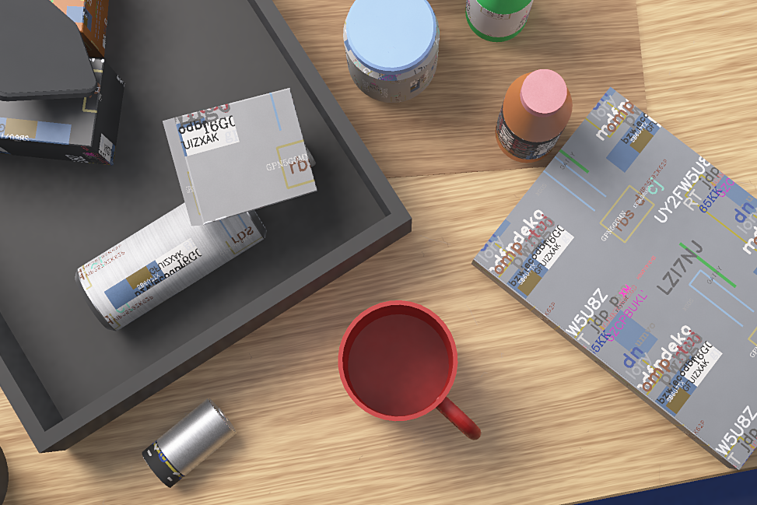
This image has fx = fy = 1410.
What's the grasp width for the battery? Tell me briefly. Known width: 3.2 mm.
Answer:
That 3.2 mm doesn't fit this picture. I'd estimate 3.2 cm.
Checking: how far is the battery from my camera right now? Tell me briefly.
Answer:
100 cm.
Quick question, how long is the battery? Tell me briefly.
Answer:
I'd put the battery at 6.4 cm.
